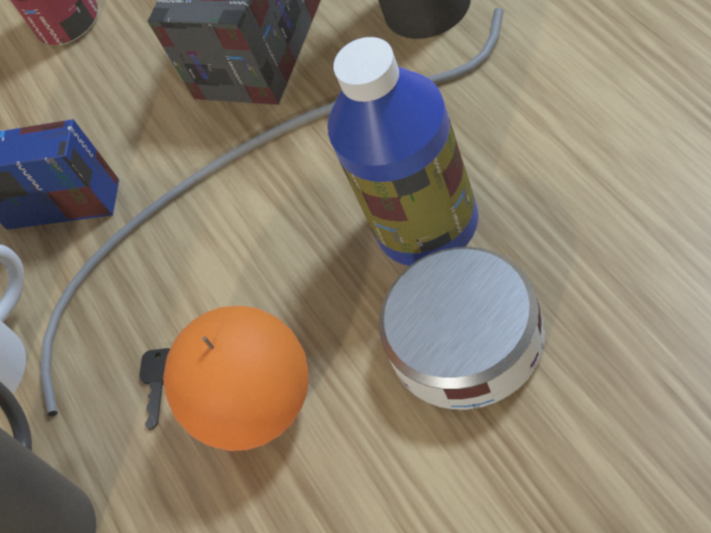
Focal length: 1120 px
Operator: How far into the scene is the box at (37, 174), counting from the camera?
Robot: about 0.698 m
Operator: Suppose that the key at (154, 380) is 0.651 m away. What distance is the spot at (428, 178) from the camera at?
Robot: about 0.582 m
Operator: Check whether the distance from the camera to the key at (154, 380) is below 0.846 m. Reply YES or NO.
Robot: YES
